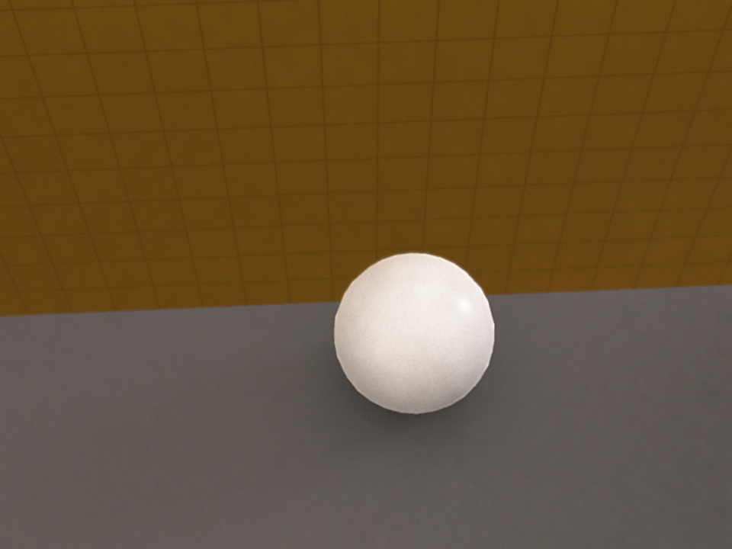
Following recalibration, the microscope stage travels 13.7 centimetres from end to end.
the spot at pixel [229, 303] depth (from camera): 109.4 centimetres
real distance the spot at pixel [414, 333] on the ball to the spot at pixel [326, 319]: 7.9 centimetres
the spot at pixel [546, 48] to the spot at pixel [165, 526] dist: 54.6 centimetres
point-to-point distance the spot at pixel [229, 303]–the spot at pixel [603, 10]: 48.3 centimetres
